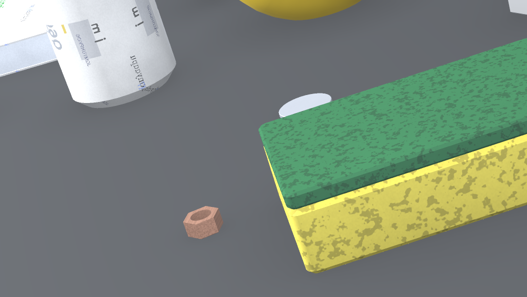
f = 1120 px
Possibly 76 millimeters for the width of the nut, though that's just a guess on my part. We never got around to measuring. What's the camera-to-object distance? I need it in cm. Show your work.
Actual span ≈ 1.5 cm
Opposite edges: (185, 229), (221, 215)
Apparent span = sqrt((221 - 185)^2 + (229 - 215)^2) = 39 px
Depth = focal length * actual span / apparent span = 1120 * 1.5 / 39 = 43.1 cm
